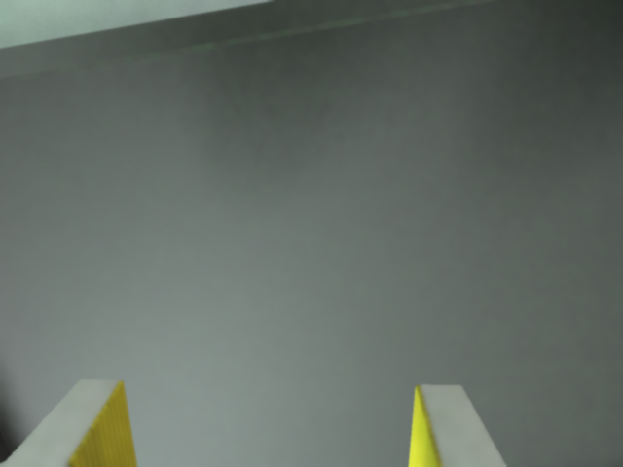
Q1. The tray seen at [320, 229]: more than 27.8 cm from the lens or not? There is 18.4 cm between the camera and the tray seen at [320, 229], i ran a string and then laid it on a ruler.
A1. No.

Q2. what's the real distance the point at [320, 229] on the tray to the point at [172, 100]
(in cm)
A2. 7

